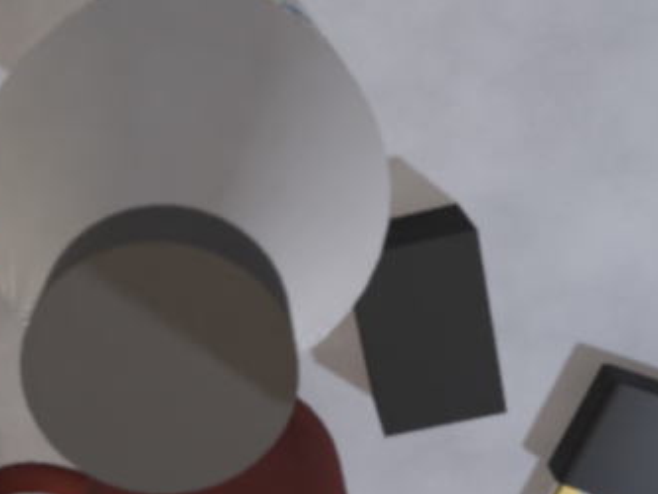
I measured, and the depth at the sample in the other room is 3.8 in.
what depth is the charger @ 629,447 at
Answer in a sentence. The distance between the lens and the charger @ 629,447 is 13.3 in.
